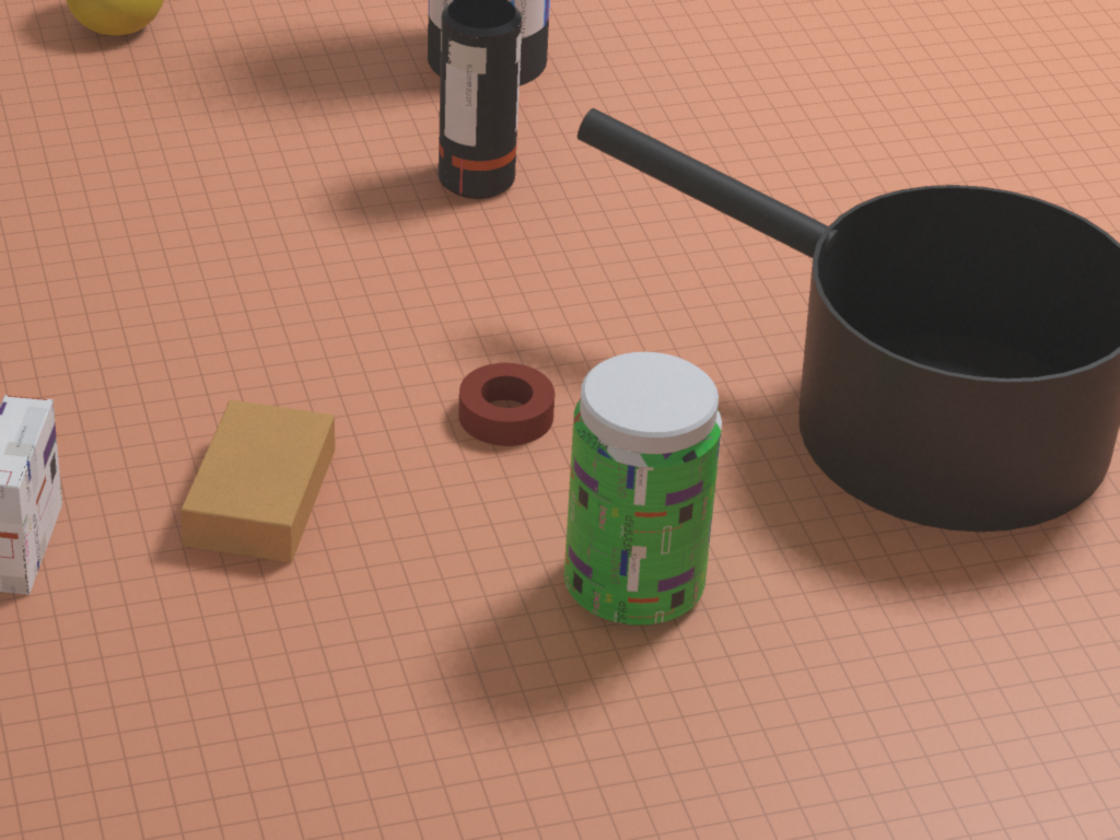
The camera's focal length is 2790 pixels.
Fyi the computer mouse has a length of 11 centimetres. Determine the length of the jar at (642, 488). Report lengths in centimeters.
about 16 centimetres

